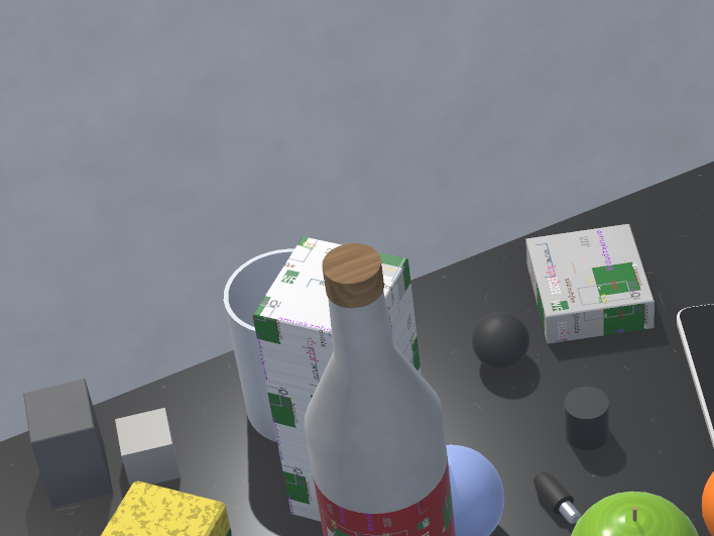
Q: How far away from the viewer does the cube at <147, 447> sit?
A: Roughly 123 cm.
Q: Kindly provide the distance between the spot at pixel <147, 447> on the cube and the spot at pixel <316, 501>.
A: Roughly 12 cm.
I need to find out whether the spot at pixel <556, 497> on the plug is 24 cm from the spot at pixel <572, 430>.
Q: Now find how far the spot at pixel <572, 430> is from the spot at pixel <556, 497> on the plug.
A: Roughly 6 cm.
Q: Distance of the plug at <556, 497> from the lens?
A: Roughly 119 cm.
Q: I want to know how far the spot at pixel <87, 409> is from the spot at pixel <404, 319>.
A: Roughly 23 cm.
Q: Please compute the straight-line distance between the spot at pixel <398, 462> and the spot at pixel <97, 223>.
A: Roughly 64 cm.
